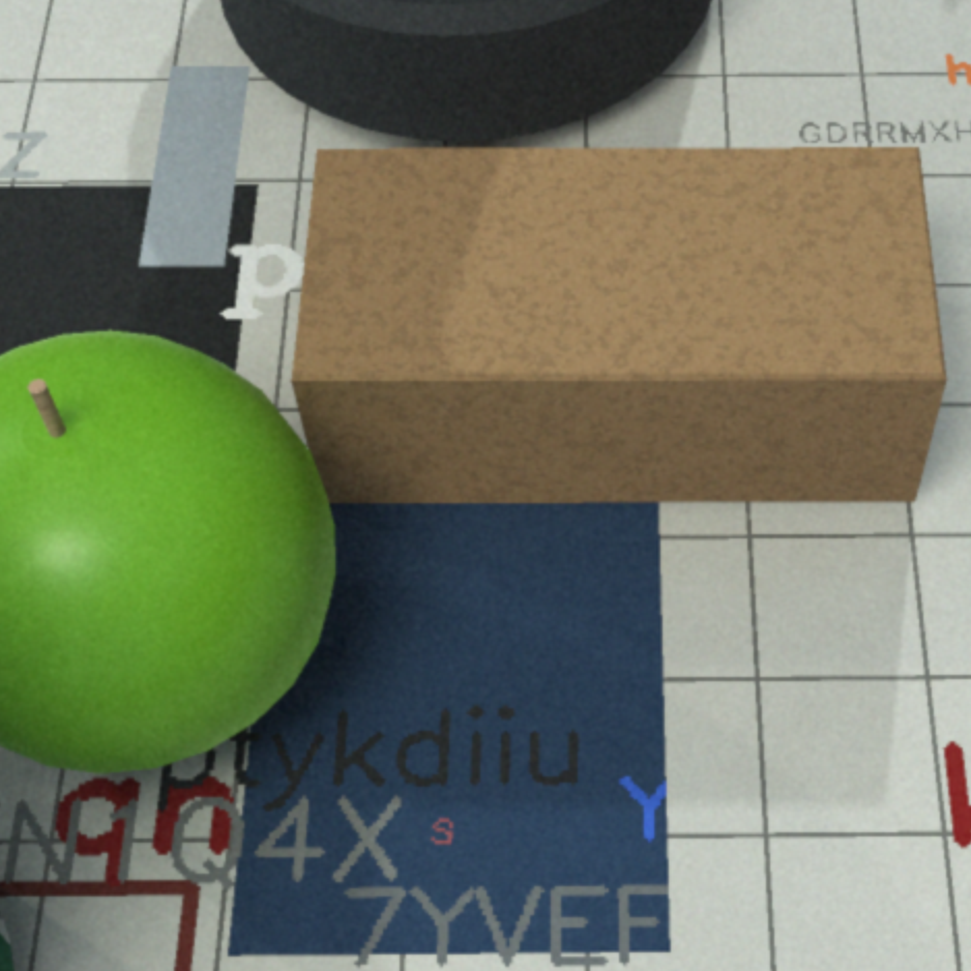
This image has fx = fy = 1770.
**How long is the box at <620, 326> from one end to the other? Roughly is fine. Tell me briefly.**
Approximately 11 cm.

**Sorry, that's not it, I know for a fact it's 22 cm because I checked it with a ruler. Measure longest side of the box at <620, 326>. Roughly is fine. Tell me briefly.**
22 cm, going by the figure you gave.

